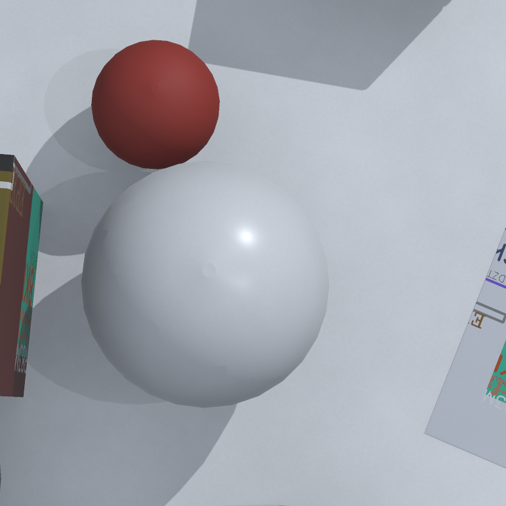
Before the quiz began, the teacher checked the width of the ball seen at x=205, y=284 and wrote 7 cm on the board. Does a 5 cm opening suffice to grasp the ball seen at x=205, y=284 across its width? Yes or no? No
